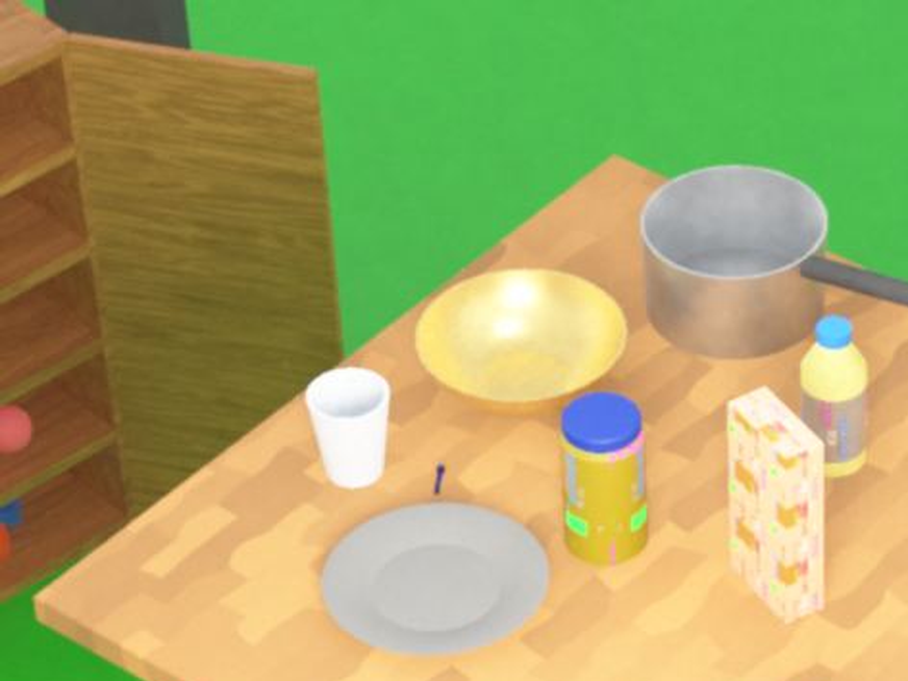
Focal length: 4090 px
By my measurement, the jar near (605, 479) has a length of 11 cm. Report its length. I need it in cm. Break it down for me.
Real span = 11.0 cm (given)
No estimate is needed, so the answer is 11.0 cm.
